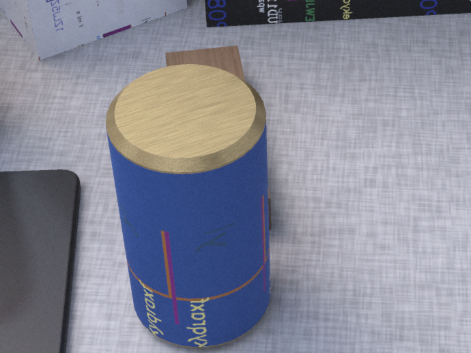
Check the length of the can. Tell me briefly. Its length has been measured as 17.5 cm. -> The span of the can along its longest direction is 17.5 cm.
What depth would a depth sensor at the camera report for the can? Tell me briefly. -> Measured from the camera, the can is 64.4 cm away.
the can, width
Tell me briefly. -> The physical width of the can comes out to 8.4 cm.
